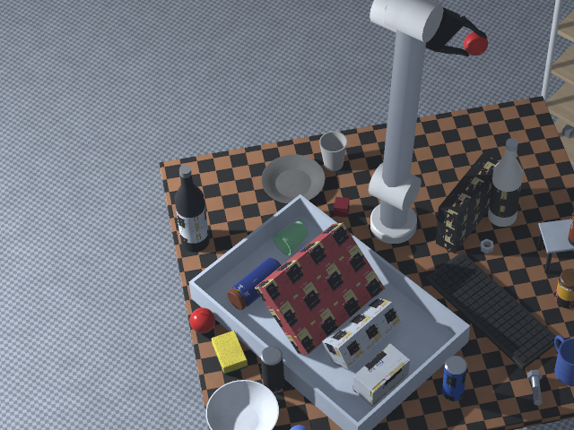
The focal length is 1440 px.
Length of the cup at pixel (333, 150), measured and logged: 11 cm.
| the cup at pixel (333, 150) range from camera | 414 cm |
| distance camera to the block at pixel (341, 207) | 400 cm |
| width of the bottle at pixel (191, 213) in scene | 8 cm |
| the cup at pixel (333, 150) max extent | 11 cm |
